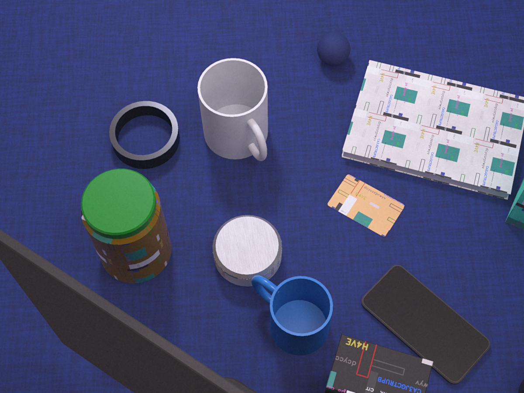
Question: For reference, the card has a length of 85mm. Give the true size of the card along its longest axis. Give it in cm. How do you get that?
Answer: Real size ~ 8.5 cm (from the question)
Answer: 8.5 cm
